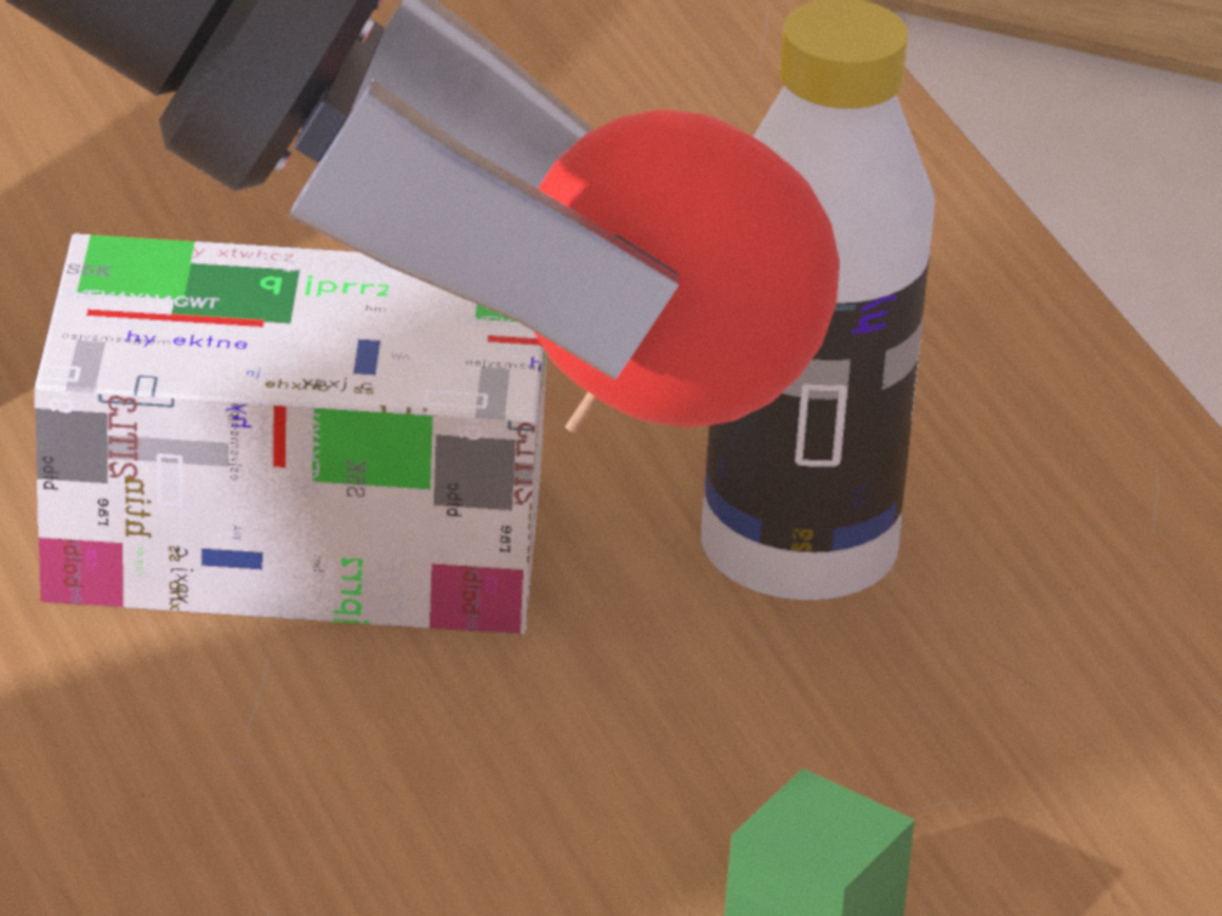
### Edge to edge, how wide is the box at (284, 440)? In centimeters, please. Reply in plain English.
I'd say 12.4 cm.

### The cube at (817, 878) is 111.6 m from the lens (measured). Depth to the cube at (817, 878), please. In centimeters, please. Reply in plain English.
111.6 m can't be right. It looks like about 111.6 cm.

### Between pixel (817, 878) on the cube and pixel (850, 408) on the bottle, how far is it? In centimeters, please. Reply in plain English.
It's about 14.9 cm.

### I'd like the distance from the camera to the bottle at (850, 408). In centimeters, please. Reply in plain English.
The bottle at (850, 408) sits about 121.6 cm away.

